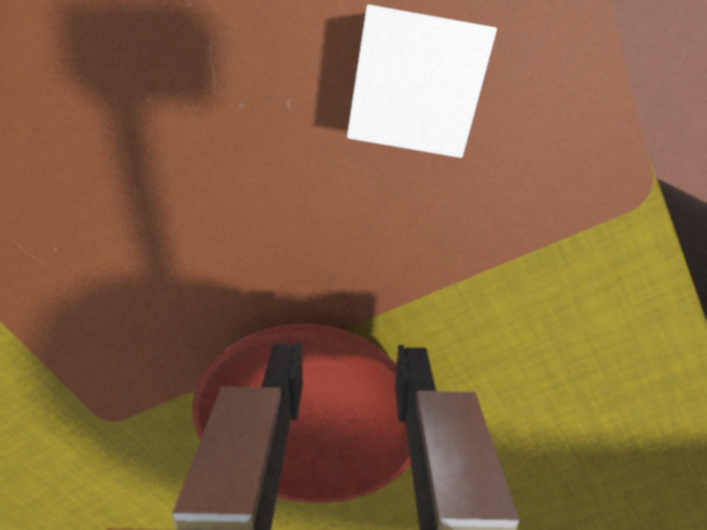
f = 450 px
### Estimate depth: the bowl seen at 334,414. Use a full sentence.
The camera sees the bowl seen at 334,414 at a depth of 0.253 meters.

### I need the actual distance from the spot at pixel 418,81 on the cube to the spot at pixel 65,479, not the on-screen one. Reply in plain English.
Straight-line distance, the spot at pixel 418,81 on the cube to the spot at pixel 65,479: 0.327 meters.

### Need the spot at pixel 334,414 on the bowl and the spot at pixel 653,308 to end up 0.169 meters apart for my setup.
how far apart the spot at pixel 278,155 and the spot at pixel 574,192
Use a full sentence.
From the spot at pixel 278,155 to the spot at pixel 574,192 it is 0.128 meters.

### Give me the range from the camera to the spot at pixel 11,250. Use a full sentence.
The spot at pixel 11,250 is at a depth of 0.221 meters.

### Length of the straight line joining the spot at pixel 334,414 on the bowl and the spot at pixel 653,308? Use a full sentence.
The segment joining the spot at pixel 334,414 on the bowl and the spot at pixel 653,308 has a length of 0.172 meters.

